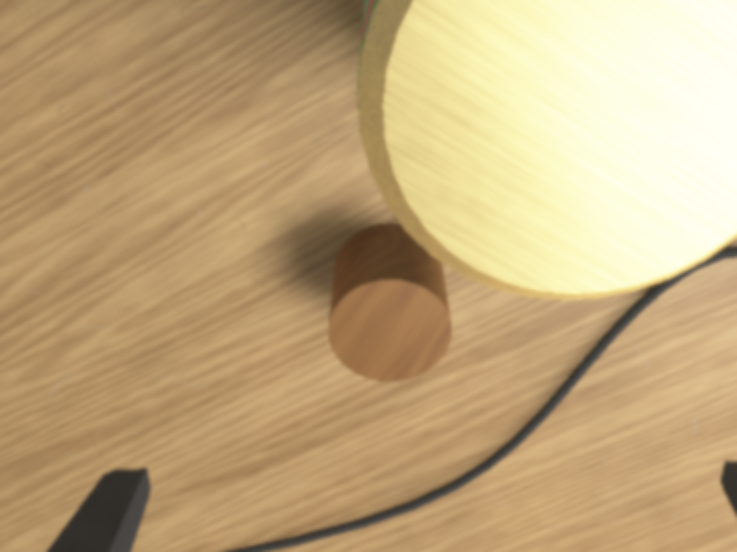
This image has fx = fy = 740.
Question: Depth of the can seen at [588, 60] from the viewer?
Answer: 10.5 centimetres

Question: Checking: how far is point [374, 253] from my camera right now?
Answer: 22.7 centimetres

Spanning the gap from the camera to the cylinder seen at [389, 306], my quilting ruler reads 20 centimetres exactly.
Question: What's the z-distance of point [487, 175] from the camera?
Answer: 10.6 centimetres

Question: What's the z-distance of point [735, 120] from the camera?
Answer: 10.1 centimetres

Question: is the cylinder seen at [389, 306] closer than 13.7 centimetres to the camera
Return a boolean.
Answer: False

